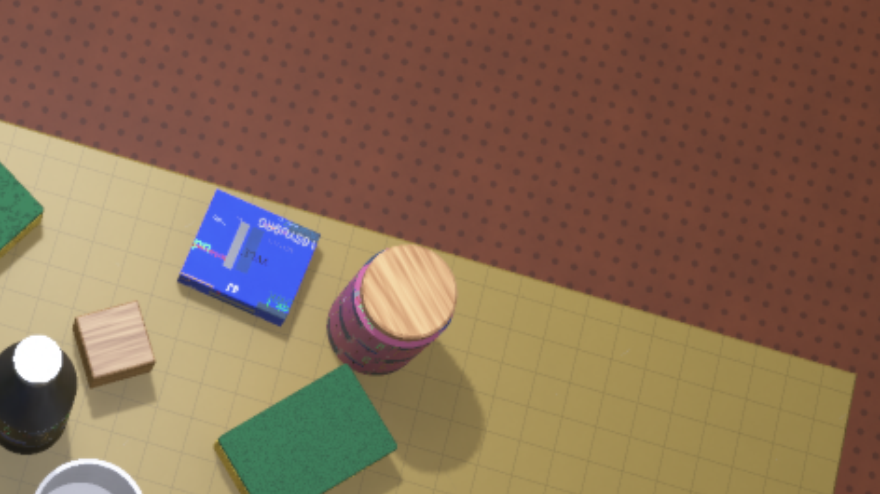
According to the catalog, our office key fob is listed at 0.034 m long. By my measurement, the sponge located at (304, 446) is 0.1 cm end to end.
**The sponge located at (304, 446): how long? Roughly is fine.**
That 0.1 cm doesn't fit this picture. I'd estimate 0.1 m.

